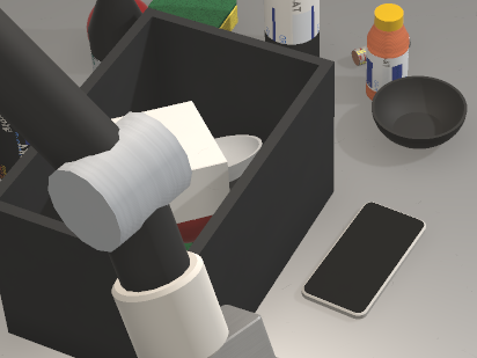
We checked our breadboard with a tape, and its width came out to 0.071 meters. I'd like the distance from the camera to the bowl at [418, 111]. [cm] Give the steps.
Real size ≈ 9.7 cm
Endpoints: (372, 112), (466, 112)
Size in pixels = 466 - 372 = 94 px
Focal length ≈ 1640 px
Depth = focal length · real size / size in pixels = 1640 · 9.7 / 94 = 169.2 cm
